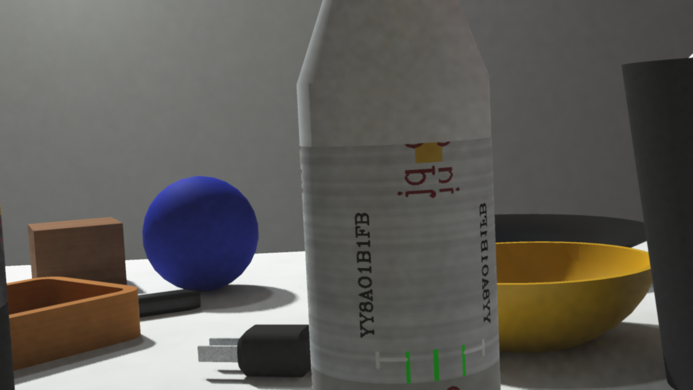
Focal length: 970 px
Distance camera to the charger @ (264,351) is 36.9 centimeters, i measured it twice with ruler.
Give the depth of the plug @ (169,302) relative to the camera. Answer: 50.3 centimeters
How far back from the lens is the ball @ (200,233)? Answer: 53.2 centimeters
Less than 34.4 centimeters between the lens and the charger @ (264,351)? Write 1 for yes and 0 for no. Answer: 0
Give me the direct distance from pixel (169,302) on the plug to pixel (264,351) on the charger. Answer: 14.7 centimeters
